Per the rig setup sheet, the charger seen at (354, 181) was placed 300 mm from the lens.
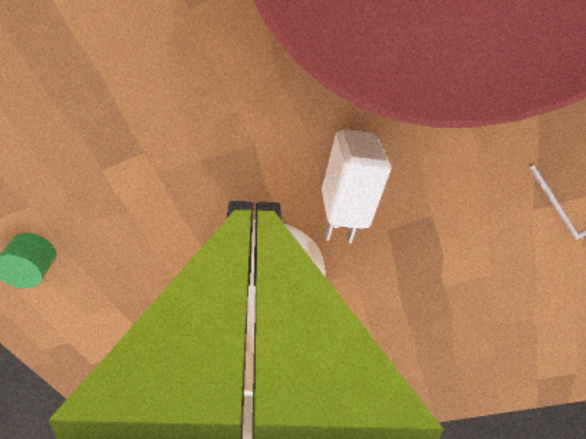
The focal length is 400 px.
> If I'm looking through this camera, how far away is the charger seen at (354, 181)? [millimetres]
300 mm
